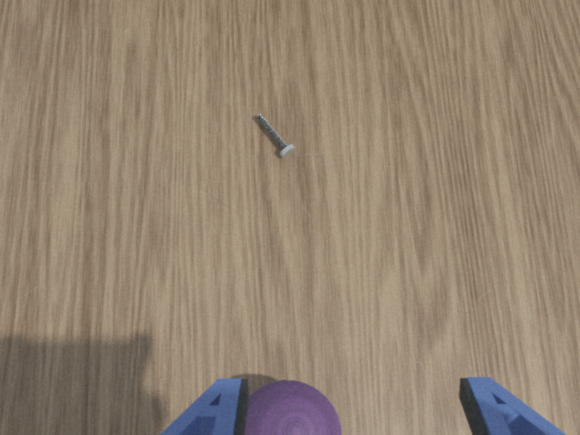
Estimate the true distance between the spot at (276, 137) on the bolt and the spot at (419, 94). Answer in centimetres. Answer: ~7.6 cm
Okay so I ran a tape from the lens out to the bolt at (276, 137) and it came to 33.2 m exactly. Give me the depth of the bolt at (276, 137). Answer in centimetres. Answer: Roughly 33.2 cm. The 33.2 m figure must have the wrong number or unit.
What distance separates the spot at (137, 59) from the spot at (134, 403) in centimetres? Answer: ~15.2 cm
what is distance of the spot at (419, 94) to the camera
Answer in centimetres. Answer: ~35.7 cm
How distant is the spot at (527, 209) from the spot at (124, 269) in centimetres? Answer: ~18.2 cm
